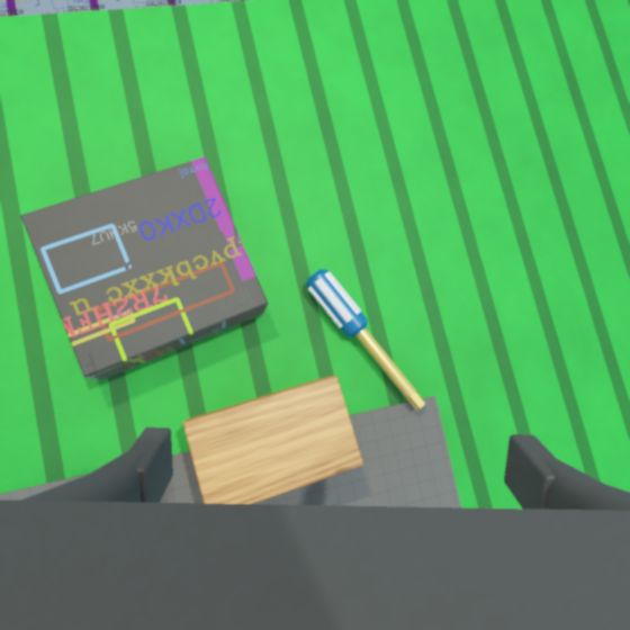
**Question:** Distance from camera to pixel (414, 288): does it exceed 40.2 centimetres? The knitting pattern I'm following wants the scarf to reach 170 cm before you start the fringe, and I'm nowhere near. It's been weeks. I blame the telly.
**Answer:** no

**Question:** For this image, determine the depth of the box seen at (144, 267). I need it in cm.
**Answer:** 26.7 centimetres

